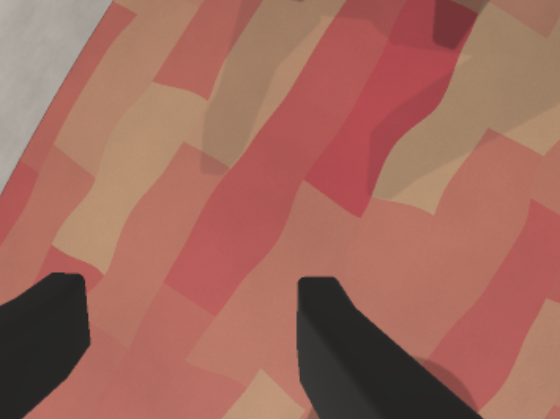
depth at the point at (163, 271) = 22.5 centimeters
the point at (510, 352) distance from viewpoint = 19.6 centimeters
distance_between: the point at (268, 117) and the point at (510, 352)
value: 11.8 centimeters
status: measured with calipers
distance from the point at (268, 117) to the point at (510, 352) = 11.8 centimeters
